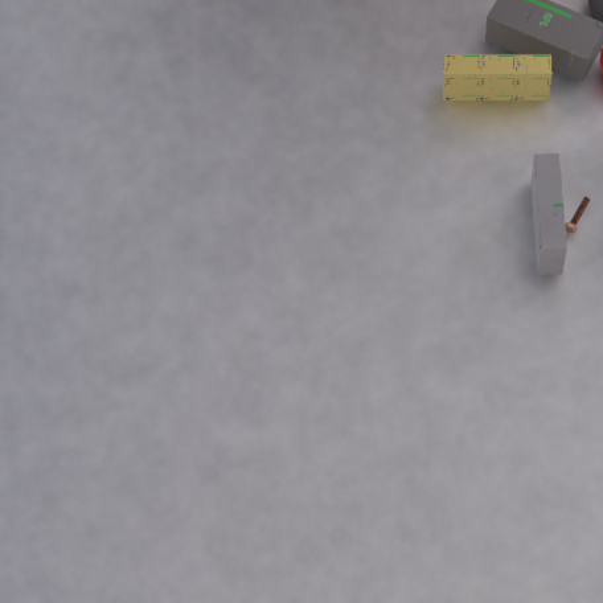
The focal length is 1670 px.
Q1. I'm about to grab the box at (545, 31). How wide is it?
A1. ~0.3 feet

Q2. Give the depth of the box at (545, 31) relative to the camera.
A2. ~9.3 feet

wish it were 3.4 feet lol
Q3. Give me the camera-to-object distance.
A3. ~9.3 feet

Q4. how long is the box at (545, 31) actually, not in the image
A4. ~0.6 feet

